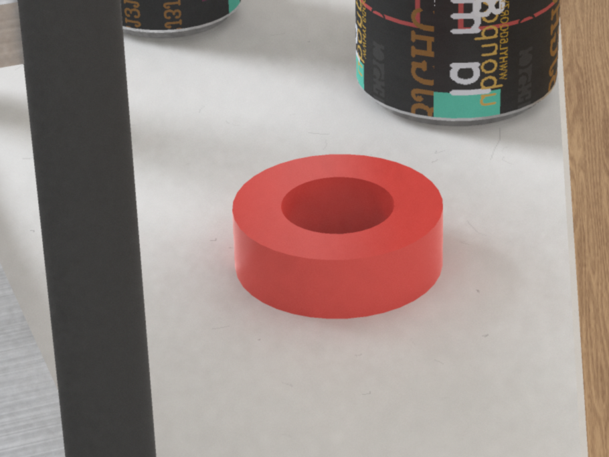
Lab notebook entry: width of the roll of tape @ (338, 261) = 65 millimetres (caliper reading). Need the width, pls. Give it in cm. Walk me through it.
Real span ≈ 6.5 cm (given)
No estimate is needed, so the answer is 6.5 cm.
